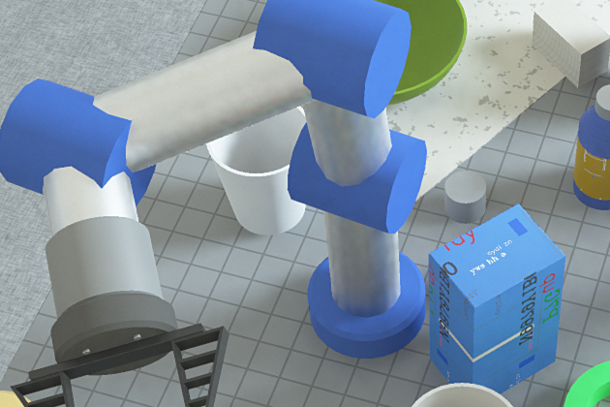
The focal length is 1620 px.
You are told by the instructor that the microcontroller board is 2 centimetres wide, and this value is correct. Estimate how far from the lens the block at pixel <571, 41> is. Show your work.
Actual size: about 5.6 cm
Edge pixels: (551, 61), (591, 18)
Size in the image = sqrt((591 - 551)^2 + (61 - 18)^2) = 59 px
Distance = focal length * actual size / size in the image = 1620 * 5.6 / 59 = 153.8 cm
